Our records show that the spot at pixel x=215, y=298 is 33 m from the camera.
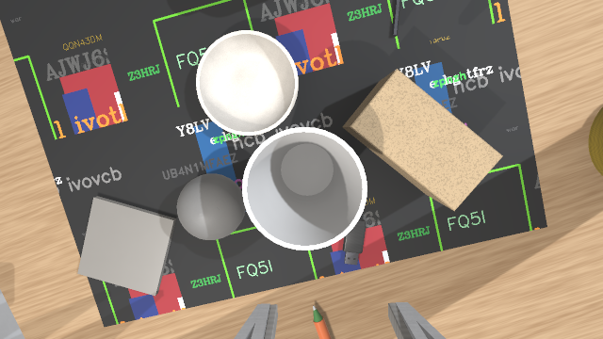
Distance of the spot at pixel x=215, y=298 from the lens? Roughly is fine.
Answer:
About 33 cm, going by the photo. Is 33 m a typo?
